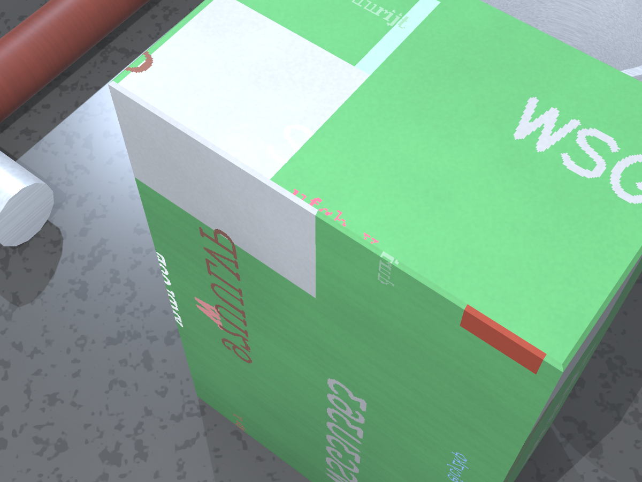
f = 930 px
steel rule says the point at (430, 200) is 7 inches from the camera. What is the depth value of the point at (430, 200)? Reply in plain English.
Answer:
Based on your figure, 7 inches.
